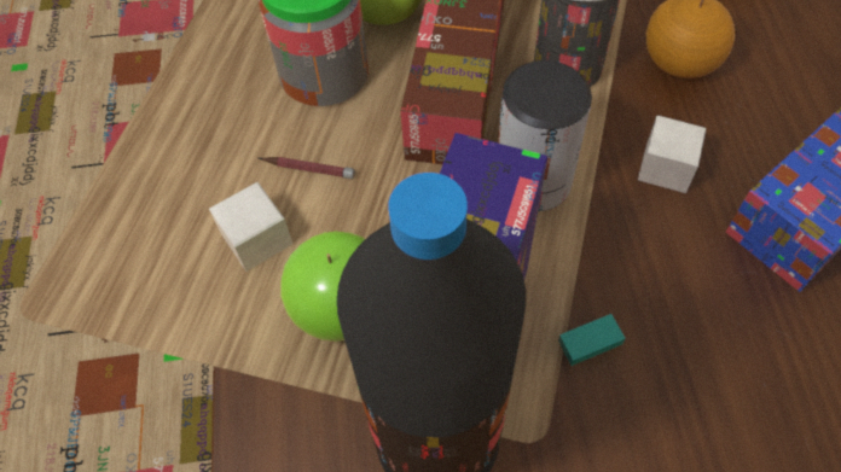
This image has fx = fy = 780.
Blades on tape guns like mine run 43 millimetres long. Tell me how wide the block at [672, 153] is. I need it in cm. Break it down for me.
Depth: about 64.7 cm
Opposite edges: (647, 147), (698, 161)
Size in the image = sqrt((698 - 647)^2 + (161 - 147)^2) = 53 px
Real size = depth * size in the image / focal length = 64.7 * 53 / 780 = 4.4 cm
